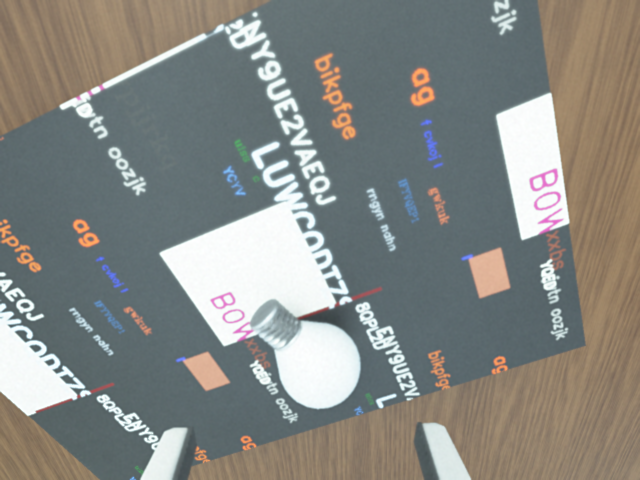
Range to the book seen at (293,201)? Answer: ~11.6 cm
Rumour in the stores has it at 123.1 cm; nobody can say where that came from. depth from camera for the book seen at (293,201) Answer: ~11.6 cm
